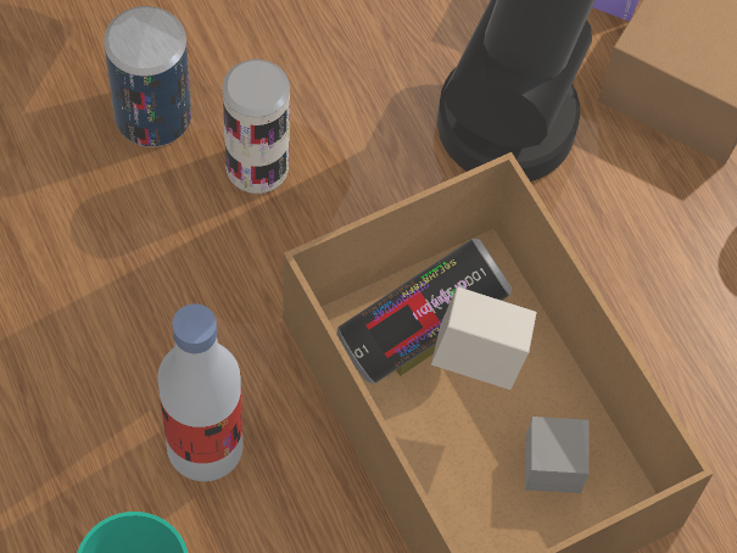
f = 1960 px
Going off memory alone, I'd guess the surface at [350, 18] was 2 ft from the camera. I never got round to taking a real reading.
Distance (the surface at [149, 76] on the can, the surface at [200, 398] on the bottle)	1 ft.
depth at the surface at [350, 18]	6 ft.
